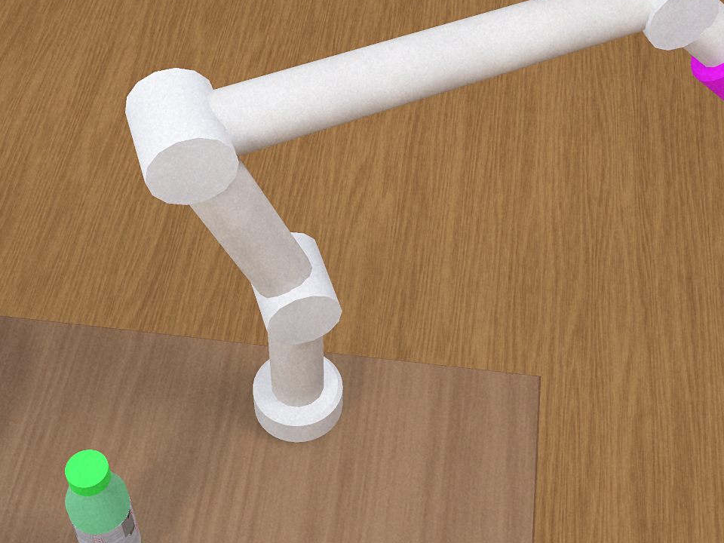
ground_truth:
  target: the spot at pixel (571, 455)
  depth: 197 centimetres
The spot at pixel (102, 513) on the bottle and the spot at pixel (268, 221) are 25 centimetres apart.
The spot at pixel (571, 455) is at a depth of 197 centimetres.
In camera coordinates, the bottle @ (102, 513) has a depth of 89.2 centimetres.
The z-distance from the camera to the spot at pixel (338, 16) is 262.2 centimetres.
